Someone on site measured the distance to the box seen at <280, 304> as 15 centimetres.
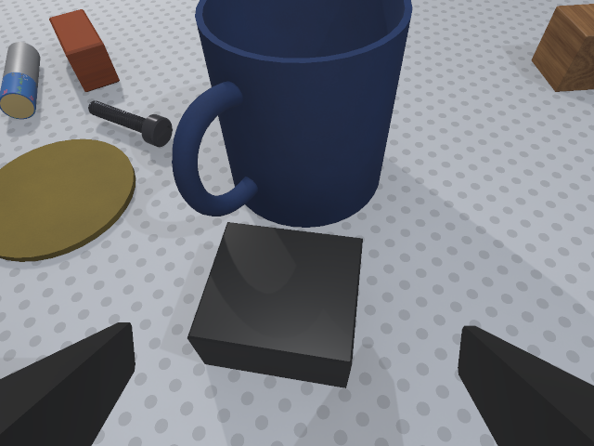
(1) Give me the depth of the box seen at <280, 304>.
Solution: 15 centimetres
